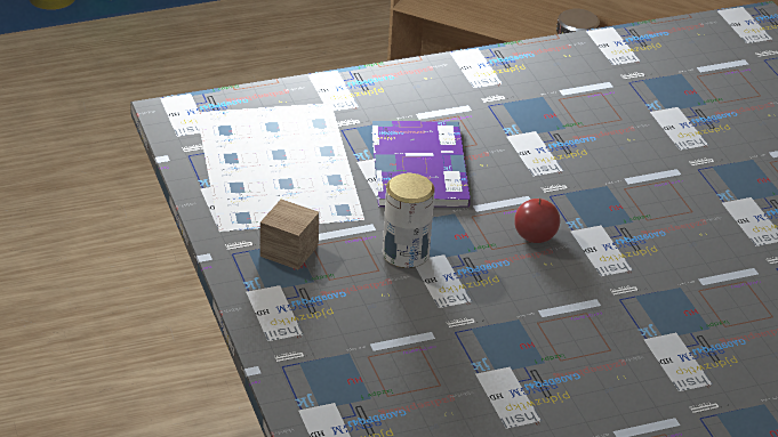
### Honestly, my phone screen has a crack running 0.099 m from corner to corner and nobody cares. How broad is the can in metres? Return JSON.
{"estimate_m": 0.06}

